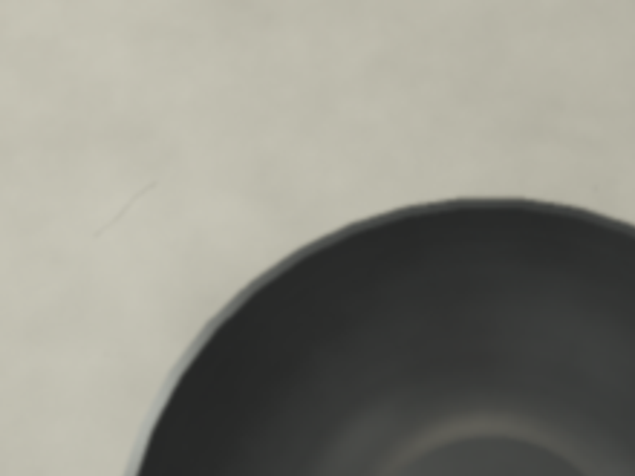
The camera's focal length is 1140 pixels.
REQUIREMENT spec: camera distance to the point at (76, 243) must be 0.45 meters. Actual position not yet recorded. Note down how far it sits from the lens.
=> The point at (76, 243) sits about 0.359 meters away.
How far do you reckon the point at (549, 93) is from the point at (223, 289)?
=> Around 0.118 meters.
